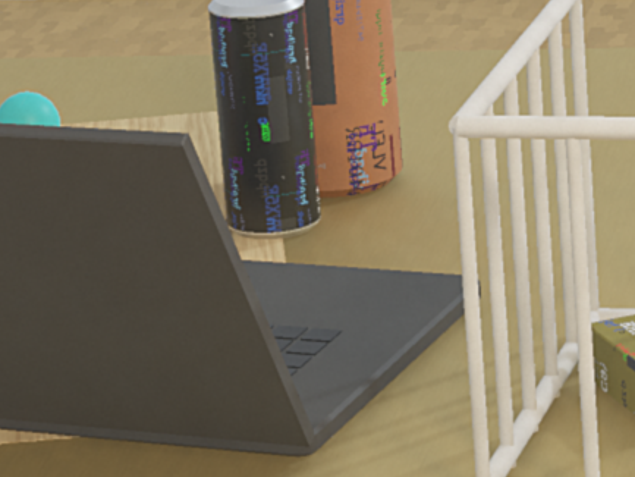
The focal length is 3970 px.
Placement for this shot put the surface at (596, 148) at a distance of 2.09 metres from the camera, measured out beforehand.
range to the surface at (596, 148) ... 2.09 metres
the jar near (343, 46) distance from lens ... 2.01 metres
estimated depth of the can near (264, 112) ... 1.96 metres
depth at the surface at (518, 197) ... 1.68 metres
